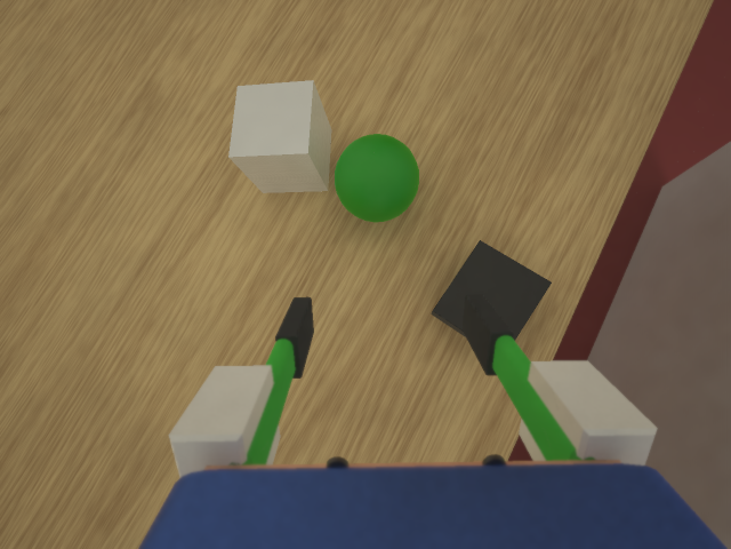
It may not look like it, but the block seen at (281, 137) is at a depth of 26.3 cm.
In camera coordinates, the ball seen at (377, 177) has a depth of 24.4 cm.
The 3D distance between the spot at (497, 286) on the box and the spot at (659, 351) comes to 67.1 cm.
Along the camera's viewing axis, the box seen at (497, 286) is 25.6 cm out.
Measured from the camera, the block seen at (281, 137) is 26.3 cm away.
